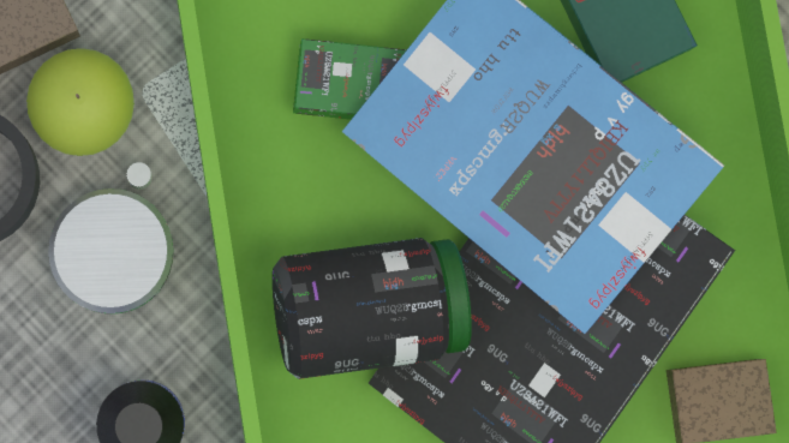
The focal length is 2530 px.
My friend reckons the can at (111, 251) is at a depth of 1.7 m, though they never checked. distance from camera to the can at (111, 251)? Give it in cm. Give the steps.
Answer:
Actual size ≈ 8.4 cm
Endpoints: (67, 295), (154, 207)
Size in the image = √((154 - 67)² + (295 - 207)²) = 124 px
Distance = focal length · actual size / size in the image = 2530 · 8.4 / 124 = 171.4 cm
